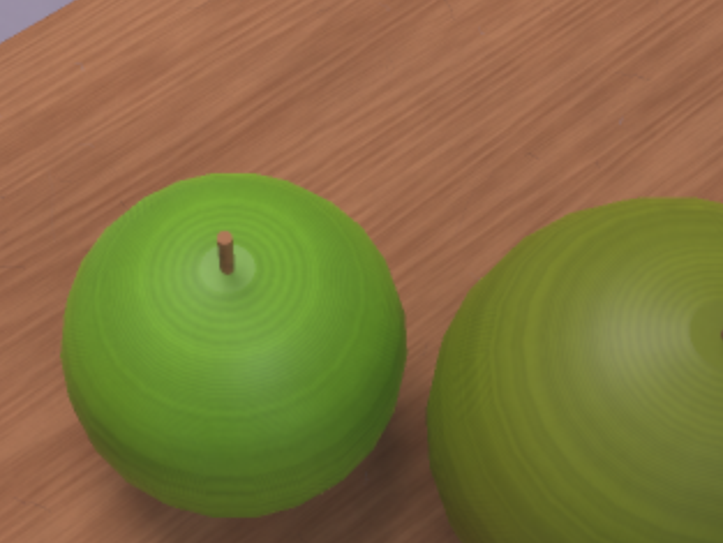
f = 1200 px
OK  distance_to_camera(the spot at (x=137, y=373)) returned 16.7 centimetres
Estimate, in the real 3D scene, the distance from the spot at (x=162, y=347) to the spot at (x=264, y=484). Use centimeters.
about 2.5 cm
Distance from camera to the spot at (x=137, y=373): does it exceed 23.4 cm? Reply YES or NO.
NO
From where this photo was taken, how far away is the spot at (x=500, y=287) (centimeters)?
about 17.1 cm
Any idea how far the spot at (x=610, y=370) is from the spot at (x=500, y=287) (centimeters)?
about 2.4 cm
